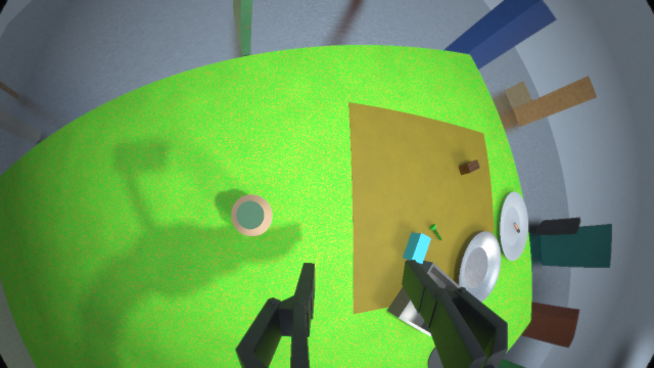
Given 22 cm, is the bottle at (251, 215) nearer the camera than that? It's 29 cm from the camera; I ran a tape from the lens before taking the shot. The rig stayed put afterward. No
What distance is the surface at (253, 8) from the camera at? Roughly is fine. 168 cm
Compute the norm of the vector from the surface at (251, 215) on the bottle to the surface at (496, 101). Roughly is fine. 361 cm
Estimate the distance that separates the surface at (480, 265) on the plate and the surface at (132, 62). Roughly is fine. 266 cm
